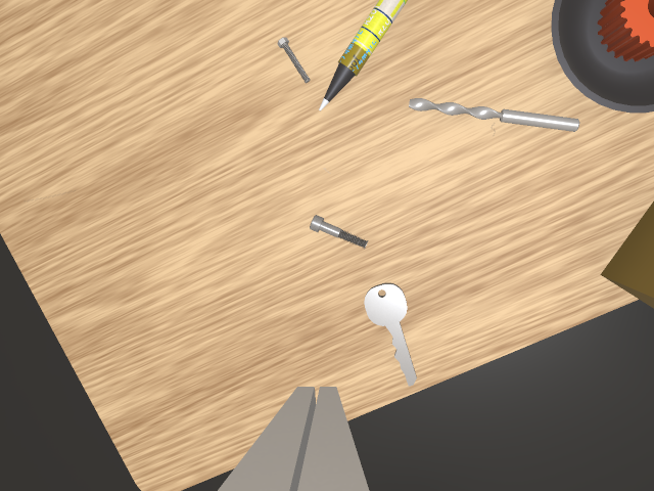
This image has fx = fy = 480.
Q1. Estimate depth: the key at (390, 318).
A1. Estimated at 23.5 centimetres.

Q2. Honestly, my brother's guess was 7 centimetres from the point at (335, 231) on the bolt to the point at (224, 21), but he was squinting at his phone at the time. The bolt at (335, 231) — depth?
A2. Somewhere near 23.1 centimetres.

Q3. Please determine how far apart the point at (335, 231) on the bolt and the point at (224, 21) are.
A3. They're about 11.4 centimetres apart.

